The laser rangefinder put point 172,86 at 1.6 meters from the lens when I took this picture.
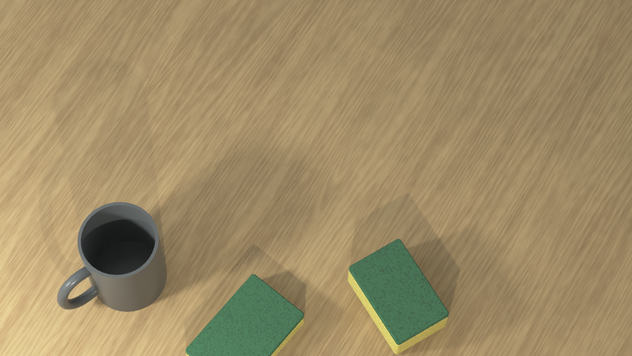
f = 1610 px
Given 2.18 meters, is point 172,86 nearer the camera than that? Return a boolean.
True
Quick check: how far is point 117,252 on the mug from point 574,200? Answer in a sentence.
The straight-line distance between point 117,252 on the mug and point 574,200 is 0.44 meters.
